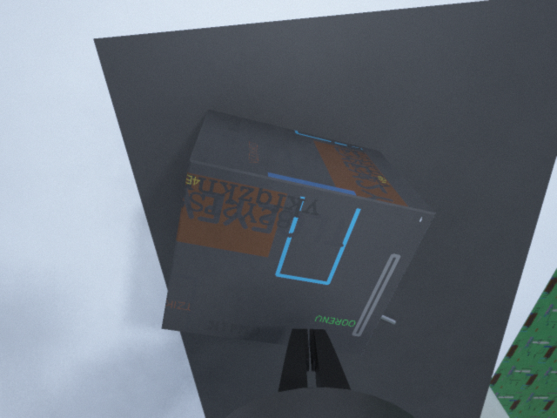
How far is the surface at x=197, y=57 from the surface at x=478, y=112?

around 17.4 centimetres

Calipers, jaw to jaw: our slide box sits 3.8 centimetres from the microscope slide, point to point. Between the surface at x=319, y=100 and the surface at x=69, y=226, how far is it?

around 18.4 centimetres

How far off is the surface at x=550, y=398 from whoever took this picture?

around 198.6 centimetres

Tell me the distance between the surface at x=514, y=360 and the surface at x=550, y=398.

around 44.4 centimetres

